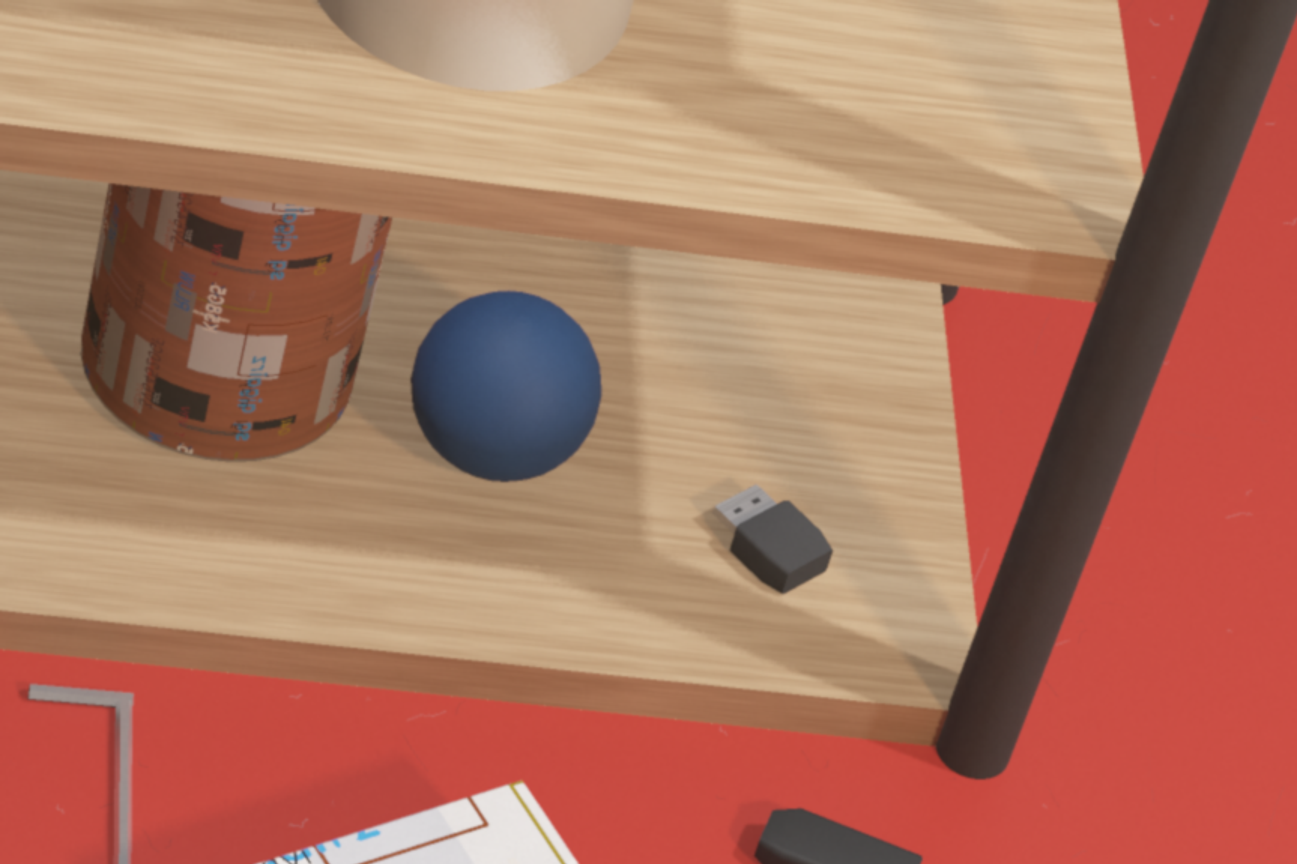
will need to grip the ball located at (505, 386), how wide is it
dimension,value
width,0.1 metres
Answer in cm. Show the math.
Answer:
True size = 10.0 cm (from the question)
Answer: 10.0 cm
